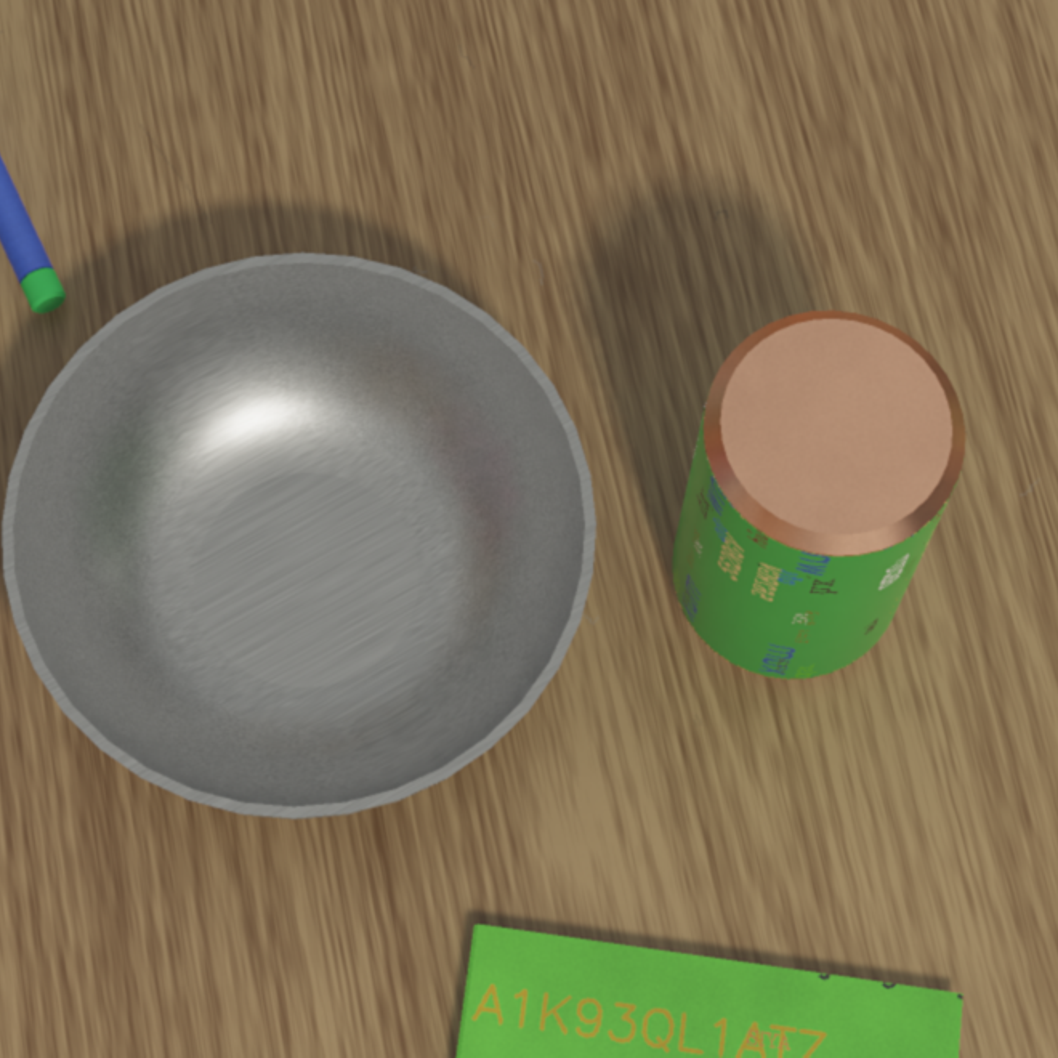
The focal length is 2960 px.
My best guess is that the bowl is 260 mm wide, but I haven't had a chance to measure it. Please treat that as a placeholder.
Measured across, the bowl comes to 161 mm.
